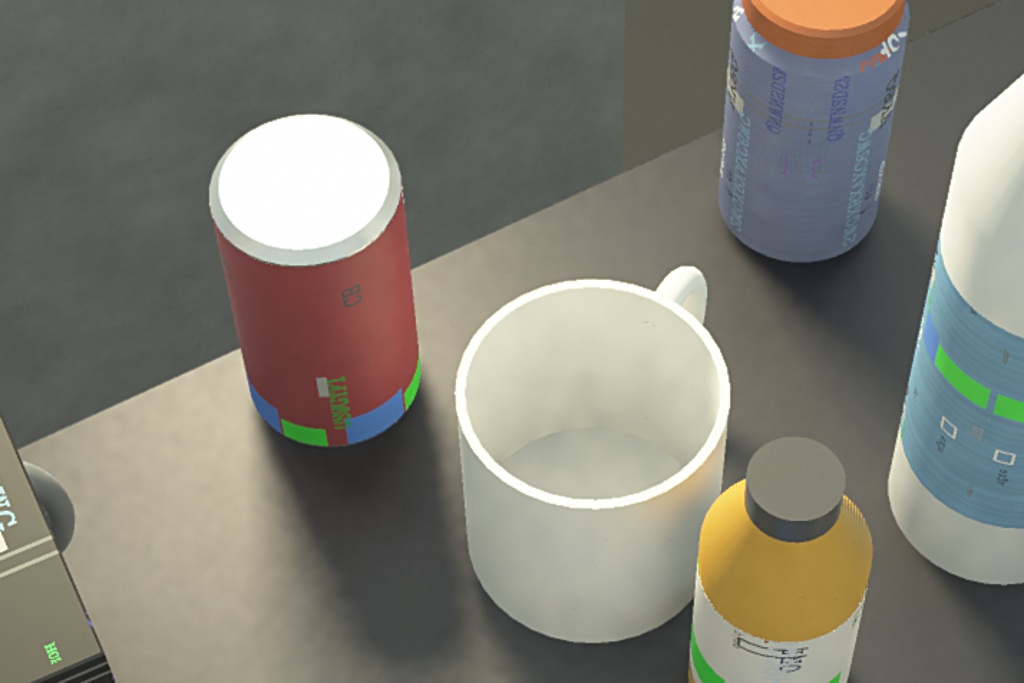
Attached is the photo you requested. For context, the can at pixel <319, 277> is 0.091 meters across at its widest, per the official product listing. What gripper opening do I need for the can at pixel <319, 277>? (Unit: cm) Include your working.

Physical size = 9.1 cm (your figure)
No estimate is needed, so the answer is 9.1 cm.
